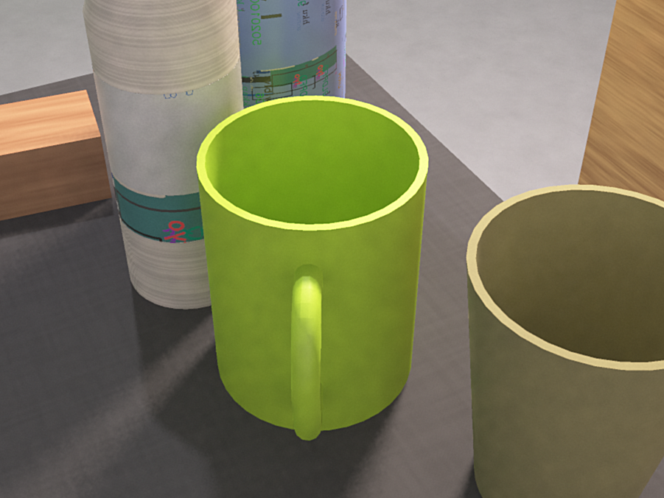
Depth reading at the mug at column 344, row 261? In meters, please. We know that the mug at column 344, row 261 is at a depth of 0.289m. 0.289
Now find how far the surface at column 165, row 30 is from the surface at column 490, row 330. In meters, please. 0.142
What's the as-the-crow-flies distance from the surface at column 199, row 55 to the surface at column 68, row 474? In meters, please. 0.147
